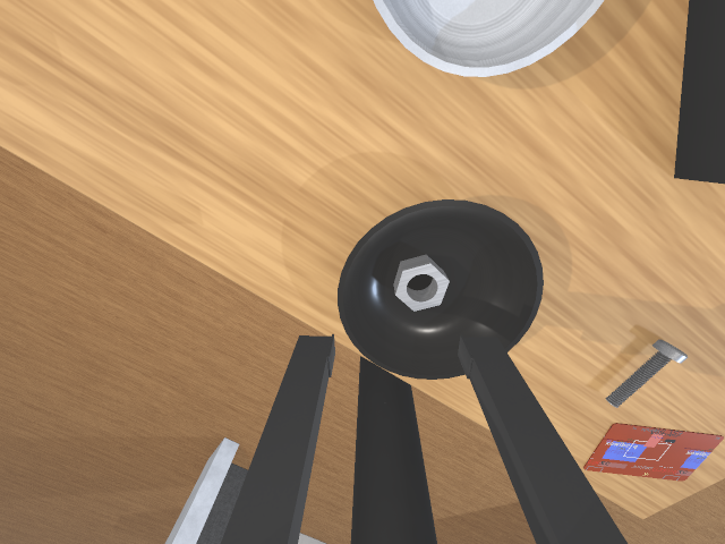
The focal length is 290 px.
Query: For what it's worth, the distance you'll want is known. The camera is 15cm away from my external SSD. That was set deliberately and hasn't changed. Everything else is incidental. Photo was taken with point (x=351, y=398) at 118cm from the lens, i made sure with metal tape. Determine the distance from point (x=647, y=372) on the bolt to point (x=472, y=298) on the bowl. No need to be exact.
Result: 12cm.
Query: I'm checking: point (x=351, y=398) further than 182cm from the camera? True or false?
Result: False.
